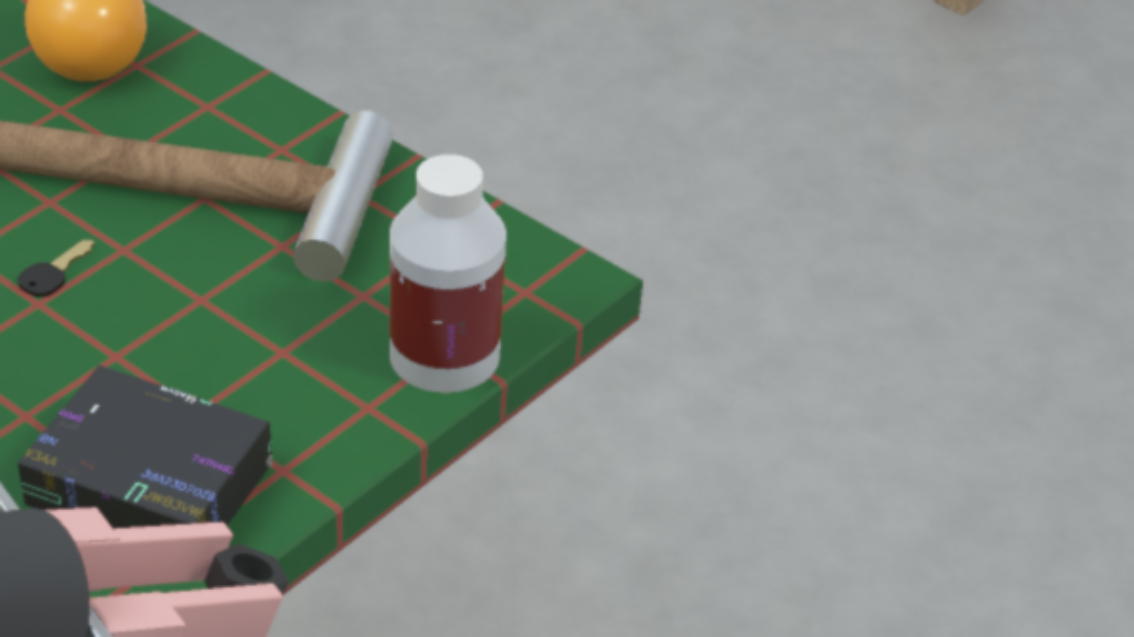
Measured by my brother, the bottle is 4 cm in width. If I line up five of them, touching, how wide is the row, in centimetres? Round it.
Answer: 20
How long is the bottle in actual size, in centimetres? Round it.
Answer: 9
